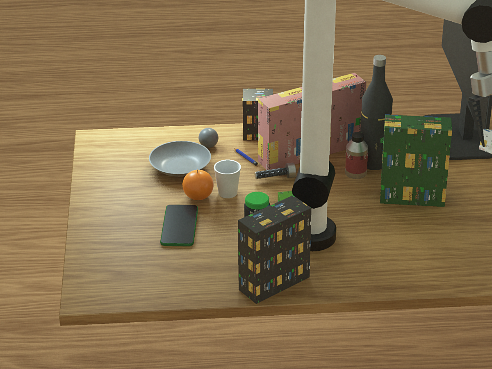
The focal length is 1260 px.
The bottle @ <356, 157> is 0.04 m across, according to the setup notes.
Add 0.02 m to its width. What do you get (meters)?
That comes to 0.06 m.
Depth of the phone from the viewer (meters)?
The camera is 2.26 m from the phone.
